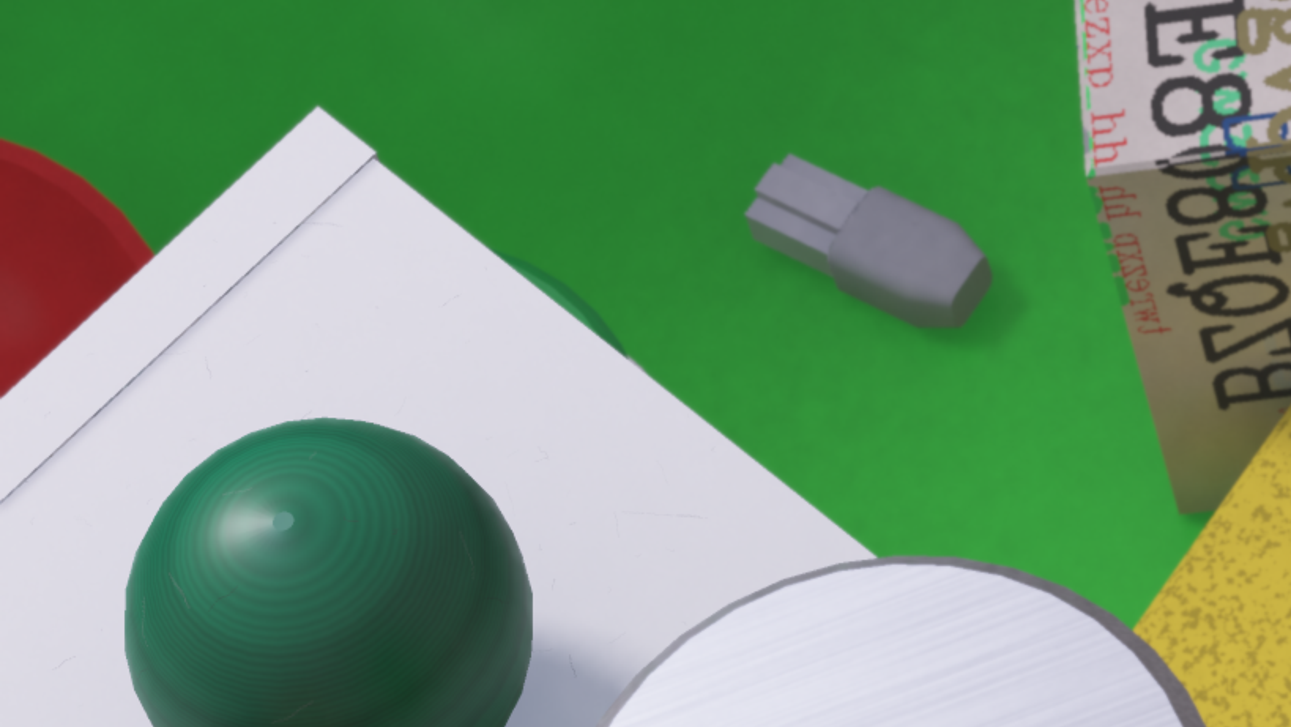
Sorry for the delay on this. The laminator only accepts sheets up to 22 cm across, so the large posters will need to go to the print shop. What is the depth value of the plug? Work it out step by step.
Real span ≈ 1.5 cm
Endpoints: (846, 292), (893, 194)
Span in the image = sqrt((893 - 846)^2 + (292 - 194)^2) = 109 px
Focal length ≈ 8610 px
Distance = focal length * real span / span in the image = 8610 * 1.5 / 109 = 118.5 cm
